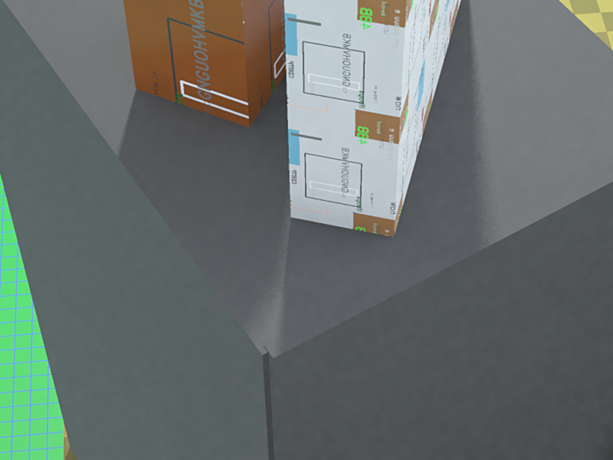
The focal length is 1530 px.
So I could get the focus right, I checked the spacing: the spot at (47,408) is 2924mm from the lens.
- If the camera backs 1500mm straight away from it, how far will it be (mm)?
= 4424
